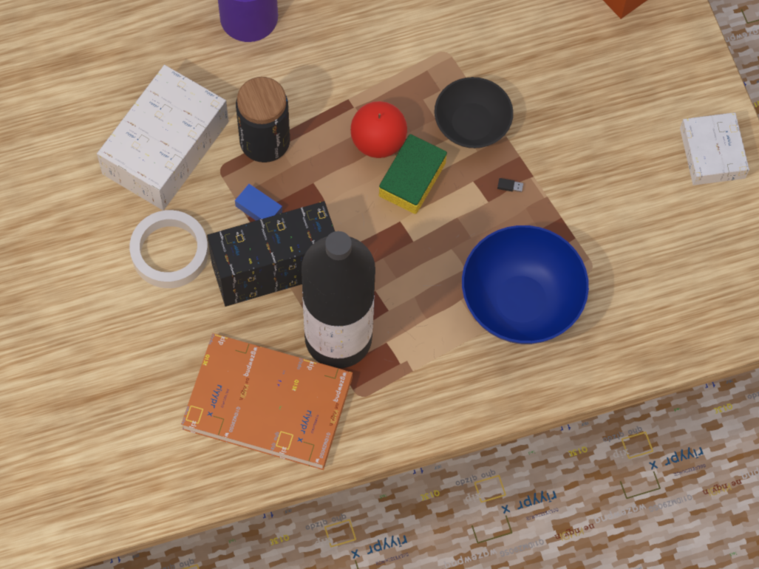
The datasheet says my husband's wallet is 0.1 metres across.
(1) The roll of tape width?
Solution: 0.1 metres
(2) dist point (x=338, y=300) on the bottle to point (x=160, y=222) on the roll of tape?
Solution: 0.38 metres
